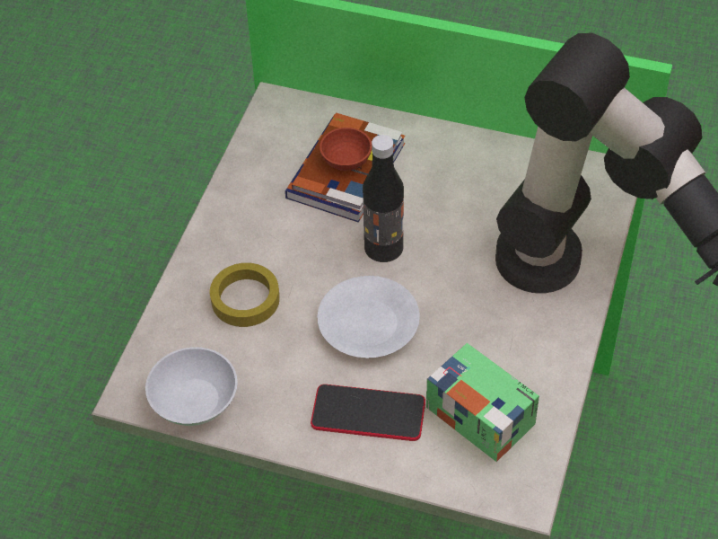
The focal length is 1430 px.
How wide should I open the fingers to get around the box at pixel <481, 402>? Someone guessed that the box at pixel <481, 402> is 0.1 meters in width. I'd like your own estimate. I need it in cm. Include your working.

Depth ≈ 195.5 cm
Edges: (439, 368), (524, 434)
Apparent size = √((524 − 439)² + (434 − 368)²) = 108 px
Real size = depth × apparent size ÷ focal length = 195.5 × 108 ÷ 1430 = 14.8 cm
